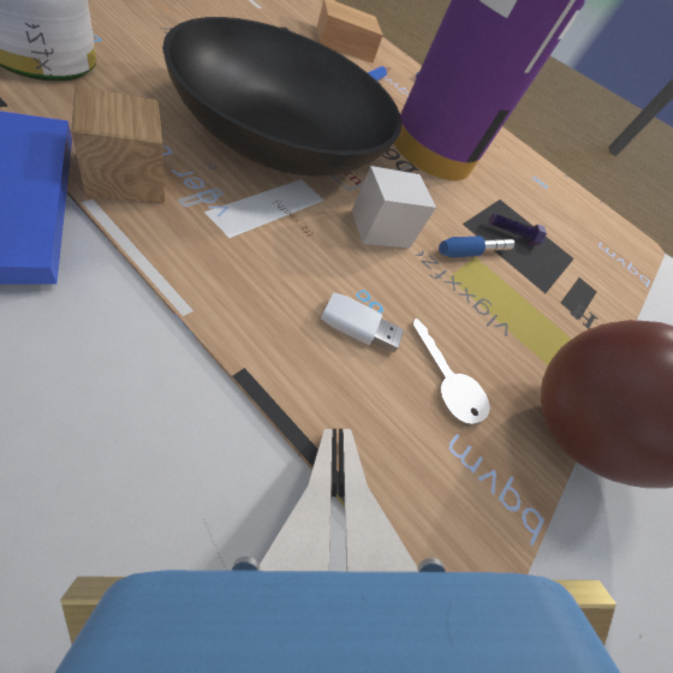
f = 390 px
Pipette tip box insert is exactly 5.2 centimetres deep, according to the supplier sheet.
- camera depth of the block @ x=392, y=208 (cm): 19.5
